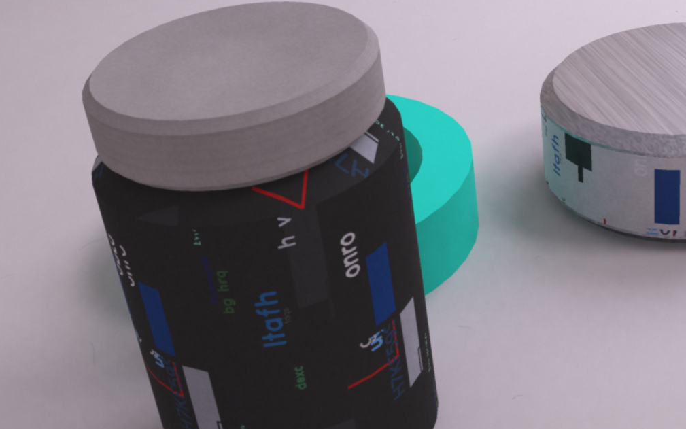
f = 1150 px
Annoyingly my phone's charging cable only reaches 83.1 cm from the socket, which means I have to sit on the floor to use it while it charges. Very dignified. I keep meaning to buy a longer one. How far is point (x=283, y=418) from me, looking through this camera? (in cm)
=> ~23.8 centimetres
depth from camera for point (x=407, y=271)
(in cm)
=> ~24.3 centimetres
